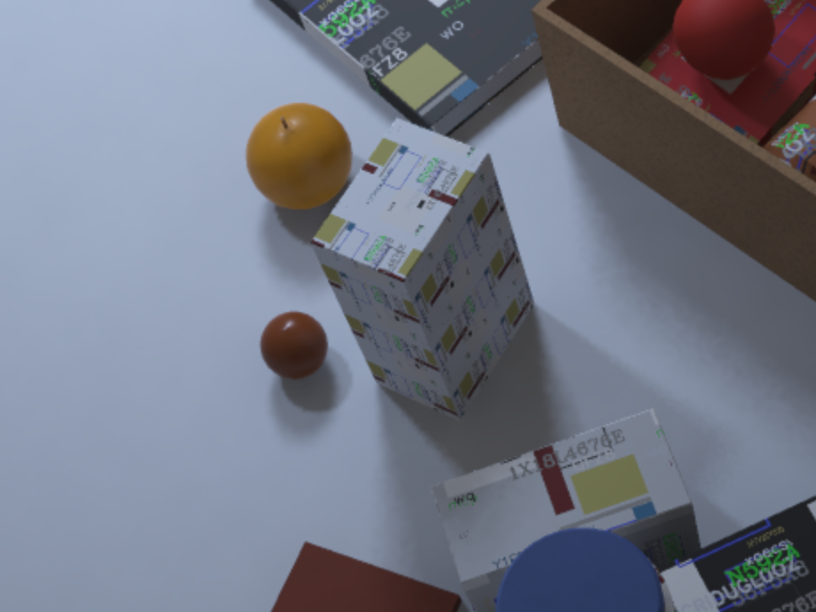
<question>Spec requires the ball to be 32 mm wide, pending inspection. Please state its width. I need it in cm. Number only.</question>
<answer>4.1</answer>
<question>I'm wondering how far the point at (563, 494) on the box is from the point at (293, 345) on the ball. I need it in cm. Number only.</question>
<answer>21.8</answer>
